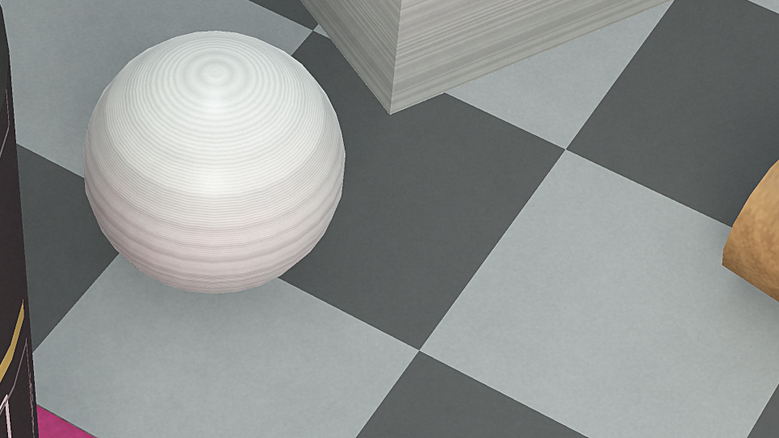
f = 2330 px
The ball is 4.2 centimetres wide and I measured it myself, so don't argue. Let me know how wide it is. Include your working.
Physical size = 4.2 cm (your figure)
So the width is 4.2 cm.
